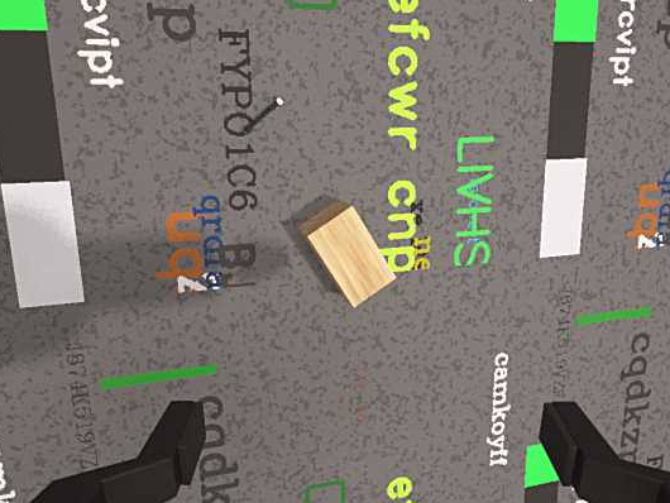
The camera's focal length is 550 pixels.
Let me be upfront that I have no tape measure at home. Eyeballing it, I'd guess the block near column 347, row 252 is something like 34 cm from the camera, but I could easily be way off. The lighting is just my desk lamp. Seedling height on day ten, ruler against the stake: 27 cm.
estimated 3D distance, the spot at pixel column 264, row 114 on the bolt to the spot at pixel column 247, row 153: 2 cm.
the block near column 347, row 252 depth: 28 cm.
